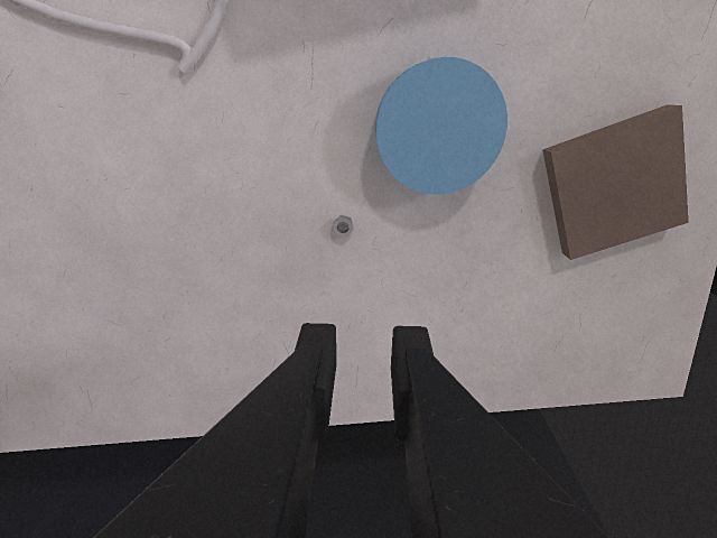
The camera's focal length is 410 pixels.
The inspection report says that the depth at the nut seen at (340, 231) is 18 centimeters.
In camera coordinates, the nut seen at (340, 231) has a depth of 18 centimeters.
